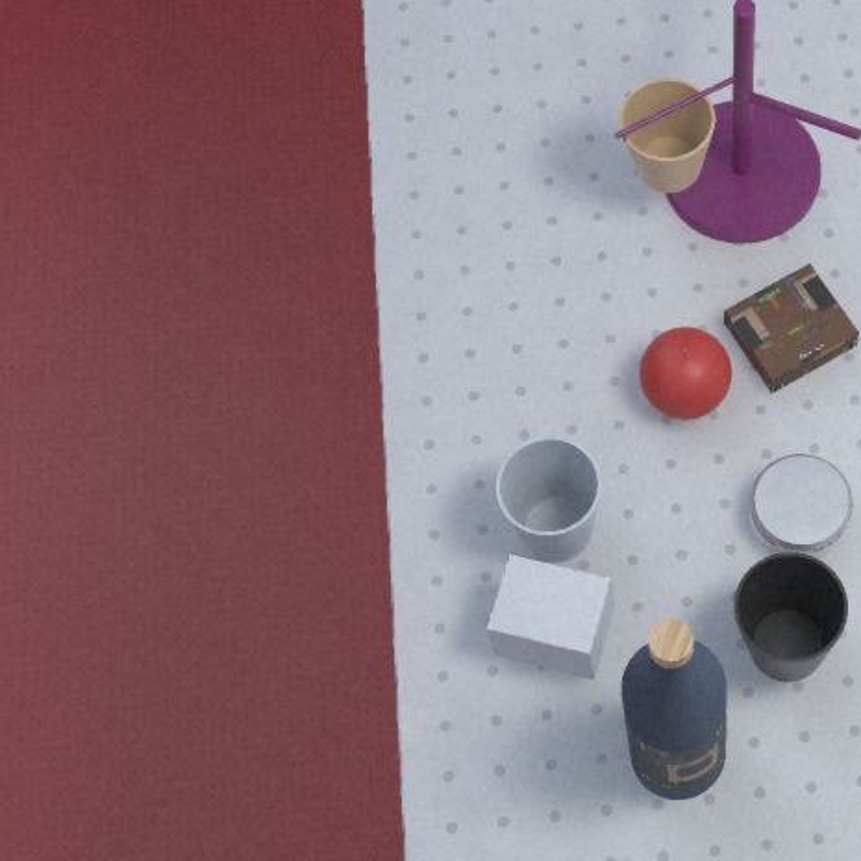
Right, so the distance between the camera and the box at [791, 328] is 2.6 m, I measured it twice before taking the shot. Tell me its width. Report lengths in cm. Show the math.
Distance ≈ 260.0 cm (given)
Opposite edges: (745, 353), (835, 302)
Apparent span = √((835 − 745)² + (353 − 302)²) = 103 px
Focal length ≈ 2180 px
Physical span = distance × apparent span / focal length = 260.0 × 103 / 2180 = 12.3 cm
